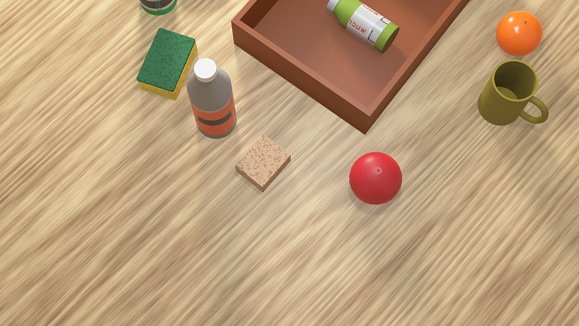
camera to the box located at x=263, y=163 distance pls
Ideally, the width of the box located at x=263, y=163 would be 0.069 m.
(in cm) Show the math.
Real size ≈ 7.0 cm
Edge pixels: (247, 180), (278, 145)
Apparent size = √((278 − 247)² + (180 − 145)²) = 47 px
Focal length ≈ 800 px
Depth = focal length × real size / apparent size = 800 × 7.0 / 47 = 119.1 cm
